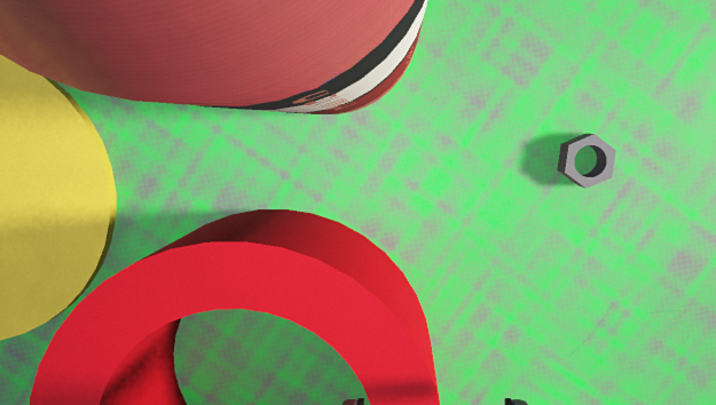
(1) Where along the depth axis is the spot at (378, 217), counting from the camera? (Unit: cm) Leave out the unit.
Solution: 17.9
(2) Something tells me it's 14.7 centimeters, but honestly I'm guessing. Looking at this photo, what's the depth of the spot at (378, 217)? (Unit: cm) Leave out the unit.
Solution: 17.9
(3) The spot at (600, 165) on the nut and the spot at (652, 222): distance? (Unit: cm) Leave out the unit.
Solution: 3
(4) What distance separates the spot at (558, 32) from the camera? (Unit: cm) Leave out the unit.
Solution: 16.4
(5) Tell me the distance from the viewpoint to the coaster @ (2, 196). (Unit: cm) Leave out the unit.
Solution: 18.4
